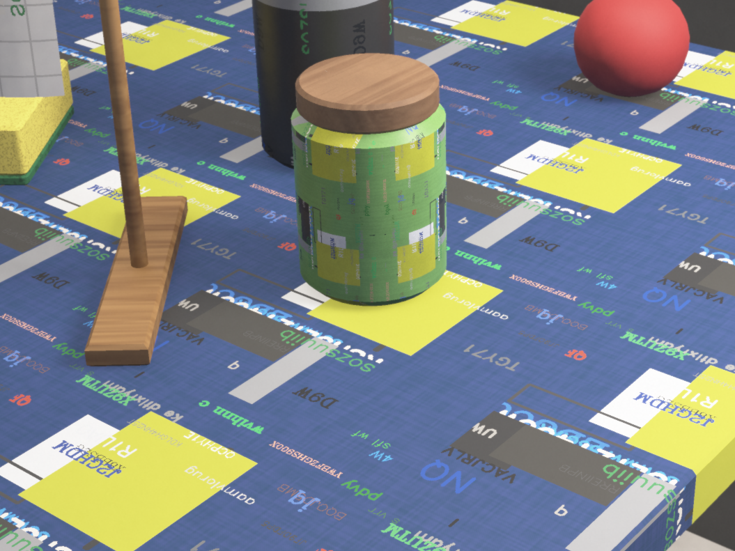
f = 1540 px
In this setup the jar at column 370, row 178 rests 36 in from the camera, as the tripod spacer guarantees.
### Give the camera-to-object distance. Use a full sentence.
The jar at column 370, row 178 is at a depth of 36 in.

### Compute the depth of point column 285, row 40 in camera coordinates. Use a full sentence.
Point column 285, row 40 sits 42.7 in from the camera.

